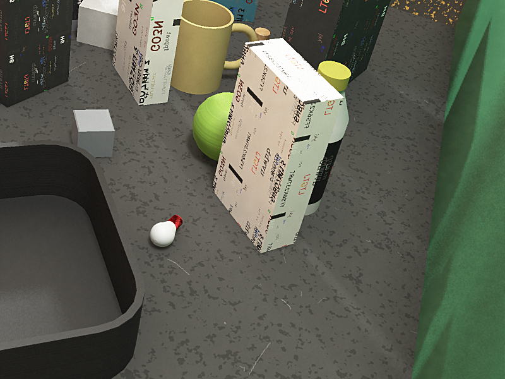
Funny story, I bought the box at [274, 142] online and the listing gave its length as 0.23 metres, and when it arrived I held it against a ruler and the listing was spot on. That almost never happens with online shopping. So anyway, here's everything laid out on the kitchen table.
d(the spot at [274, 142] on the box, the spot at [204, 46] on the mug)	0.304 metres
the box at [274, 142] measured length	0.23 metres
